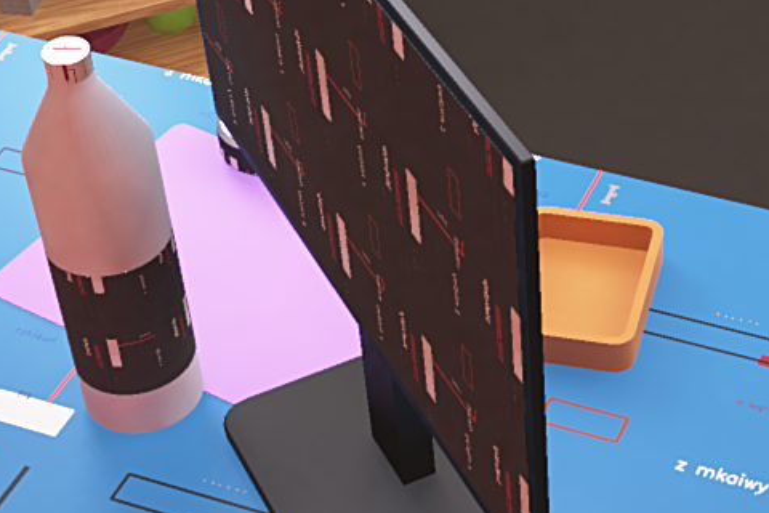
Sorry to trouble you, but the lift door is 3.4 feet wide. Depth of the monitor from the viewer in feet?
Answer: 4 feet
